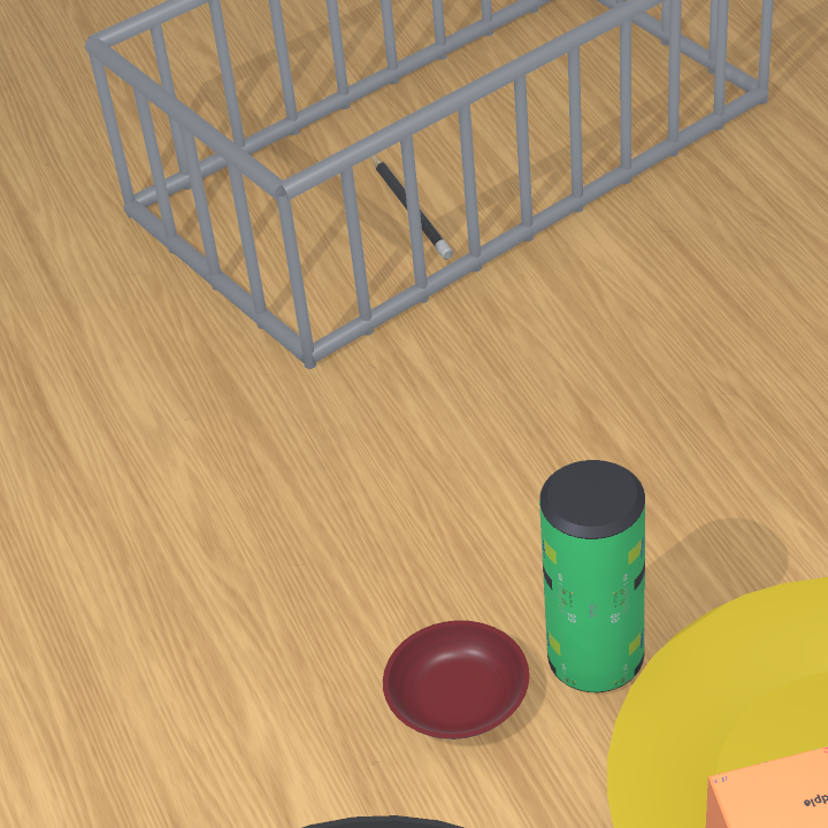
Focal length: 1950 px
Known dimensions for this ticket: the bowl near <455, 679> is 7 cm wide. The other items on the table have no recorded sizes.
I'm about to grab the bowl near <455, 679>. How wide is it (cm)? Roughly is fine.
7 cm
